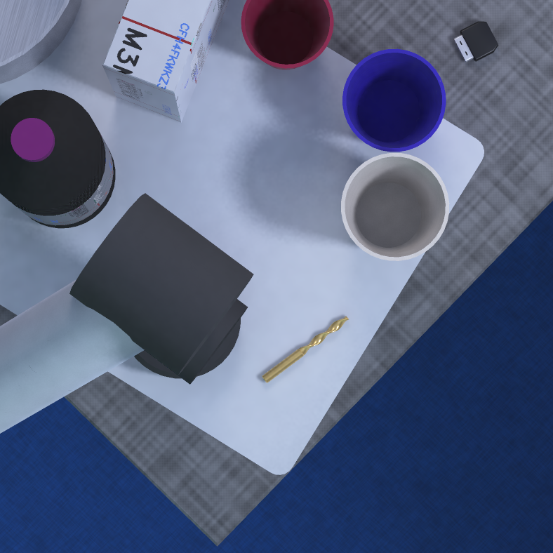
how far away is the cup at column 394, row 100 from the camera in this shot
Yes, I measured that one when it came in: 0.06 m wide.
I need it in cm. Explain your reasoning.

True size ≈ 6.0 cm (your figure)
Opposite edges: (342, 100), (445, 100)
Size in the image = 445 − 342 = 103 px
Focal length ≈ 2690 px
Depth = focal length × true size / size in the image = 2690 × 6.0 / 103 = 156.7 cm
